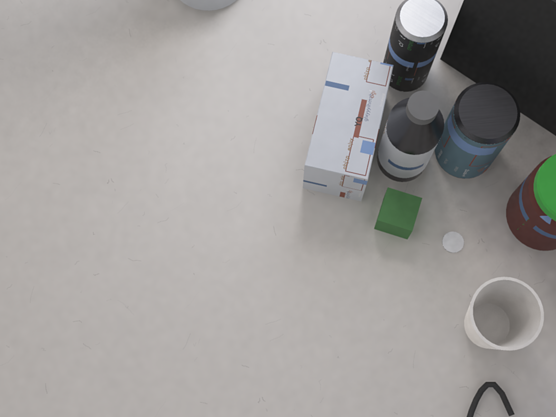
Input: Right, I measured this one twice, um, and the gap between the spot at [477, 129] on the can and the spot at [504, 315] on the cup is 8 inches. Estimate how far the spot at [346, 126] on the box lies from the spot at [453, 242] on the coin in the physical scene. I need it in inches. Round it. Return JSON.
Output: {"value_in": 7}
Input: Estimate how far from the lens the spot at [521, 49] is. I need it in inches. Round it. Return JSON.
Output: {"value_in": 34}
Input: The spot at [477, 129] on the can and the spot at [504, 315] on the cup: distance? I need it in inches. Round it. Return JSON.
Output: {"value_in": 8}
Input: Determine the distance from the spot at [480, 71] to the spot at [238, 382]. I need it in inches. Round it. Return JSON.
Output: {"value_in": 17}
